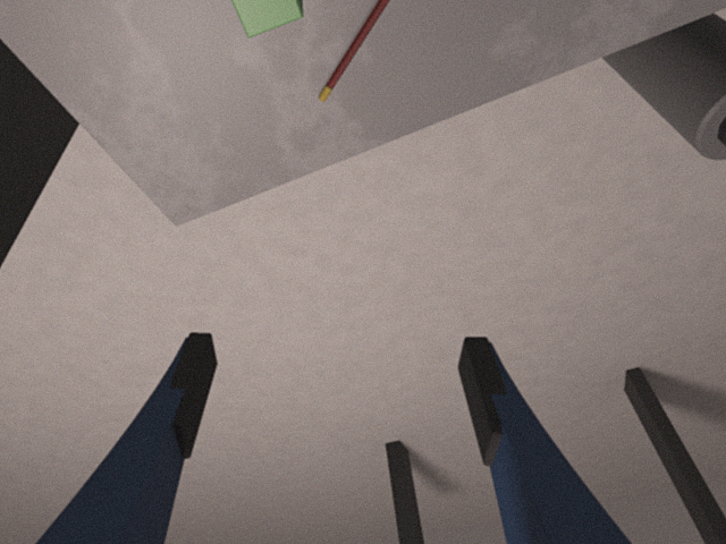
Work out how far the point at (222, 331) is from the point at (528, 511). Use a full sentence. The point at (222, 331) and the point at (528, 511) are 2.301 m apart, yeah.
From the point at (222, 331) to the point at (528, 511) it is 2.301 m.

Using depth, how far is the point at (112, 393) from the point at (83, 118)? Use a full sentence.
Between the point at (112, 393) and the point at (83, 118), the distance is 2.571 m.

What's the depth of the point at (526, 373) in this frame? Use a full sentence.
The point at (526, 373) is at a depth of 2.937 m.

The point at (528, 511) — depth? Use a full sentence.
The camera is separated from the point at (528, 511) by 0.138 m.

